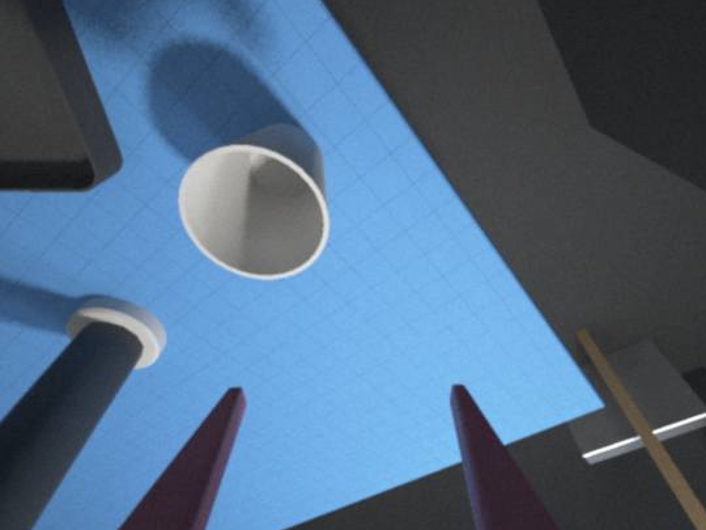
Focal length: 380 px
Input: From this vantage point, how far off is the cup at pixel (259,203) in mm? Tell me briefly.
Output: 305 mm, roughly.
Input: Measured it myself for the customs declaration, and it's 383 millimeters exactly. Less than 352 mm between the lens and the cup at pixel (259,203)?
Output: nope
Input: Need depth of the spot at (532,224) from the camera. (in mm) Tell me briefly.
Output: The depth is 1374 mm.
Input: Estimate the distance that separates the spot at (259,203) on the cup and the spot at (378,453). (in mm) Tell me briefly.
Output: It comes to 537 mm.
